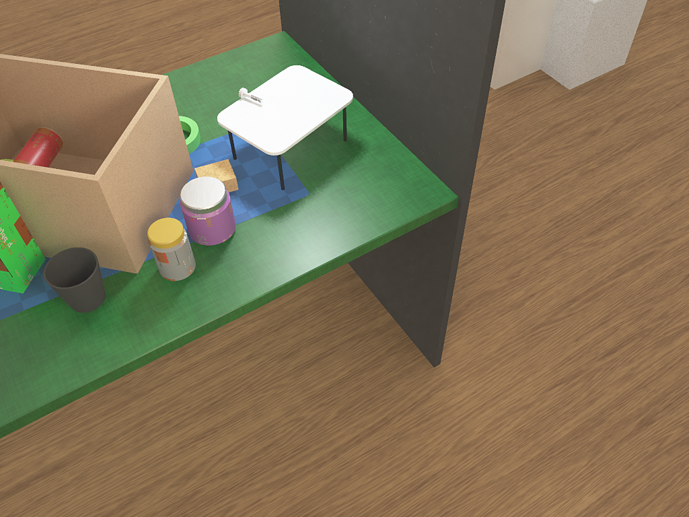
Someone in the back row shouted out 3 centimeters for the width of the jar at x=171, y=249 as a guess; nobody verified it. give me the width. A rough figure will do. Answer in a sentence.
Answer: In reality, the jar at x=171, y=249 is 6 centimeters wide.
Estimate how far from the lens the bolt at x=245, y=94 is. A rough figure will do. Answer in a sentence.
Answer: The camera is separated from the bolt at x=245, y=94 by 125 centimeters.
